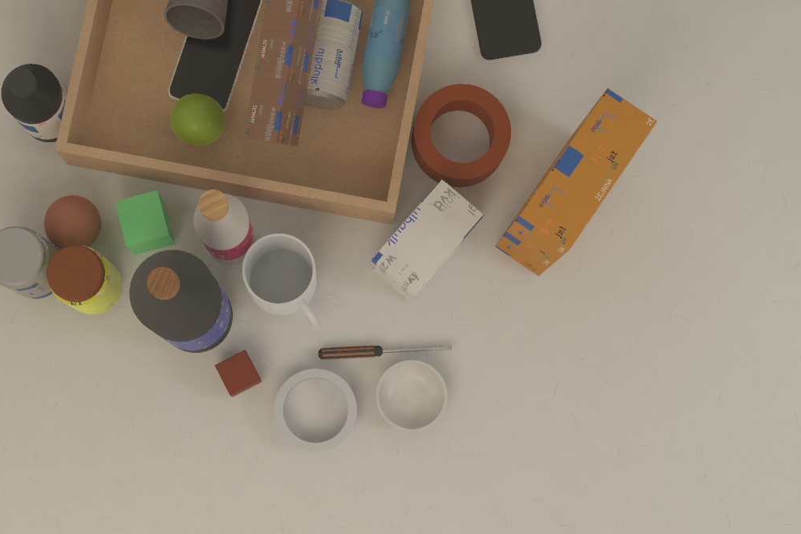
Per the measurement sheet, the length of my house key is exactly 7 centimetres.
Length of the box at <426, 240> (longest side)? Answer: 13 centimetres
